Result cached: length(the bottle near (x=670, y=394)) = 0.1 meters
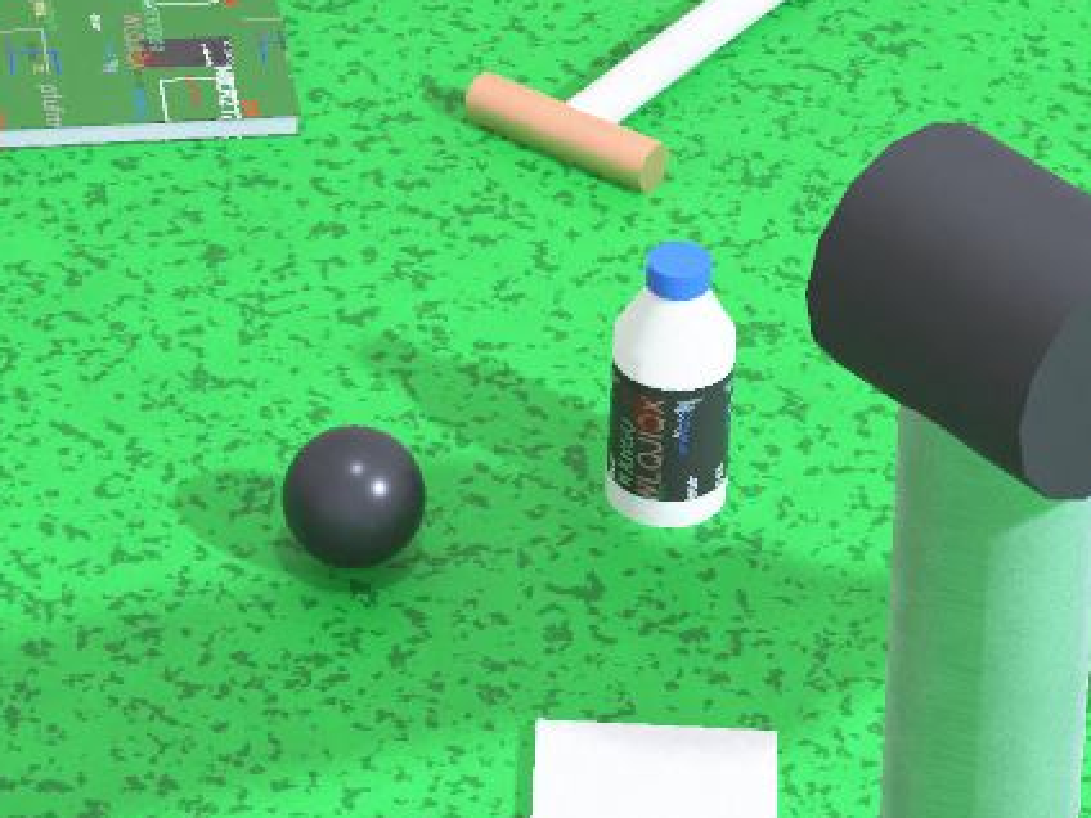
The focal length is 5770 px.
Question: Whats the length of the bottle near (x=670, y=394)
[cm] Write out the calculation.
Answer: True span = 10.0 cm (as stated)
So the length is 10.0 cm.
